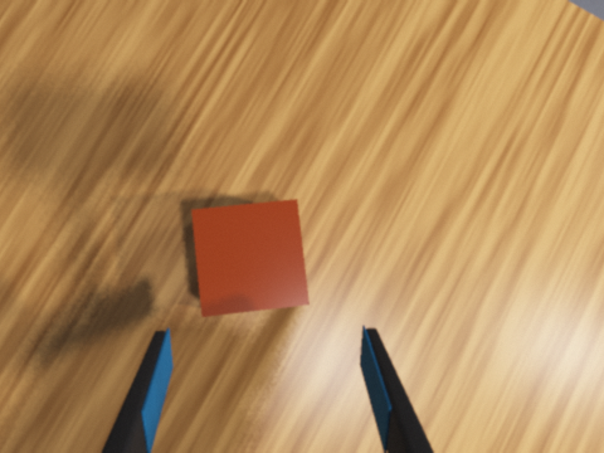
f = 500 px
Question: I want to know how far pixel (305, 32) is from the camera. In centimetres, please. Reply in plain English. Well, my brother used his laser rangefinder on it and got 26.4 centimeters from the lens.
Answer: Seen from the camera, pixel (305, 32) lies at a depth of 26.4 centimeters.

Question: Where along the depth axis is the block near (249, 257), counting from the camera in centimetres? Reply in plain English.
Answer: The depth of the block near (249, 257) is 20.5 centimeters.

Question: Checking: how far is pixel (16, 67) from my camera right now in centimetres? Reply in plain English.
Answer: In camera coordinates, pixel (16, 67) has a depth of 24.6 centimeters.

